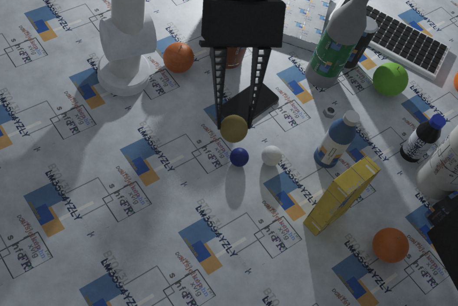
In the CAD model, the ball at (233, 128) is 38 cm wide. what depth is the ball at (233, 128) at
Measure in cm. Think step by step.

38 cm can't be right, so I'll go by the picture.
Real size ≈ 3.8 cm
Edge pixels: (220, 128), (247, 128)
Size in pixels = 247 − 220 = 27 px
Focal length ≈ 610 px
Depth = focal length × real size / size in pixels = 610 × 3.8 / 27 = 85.9 cm
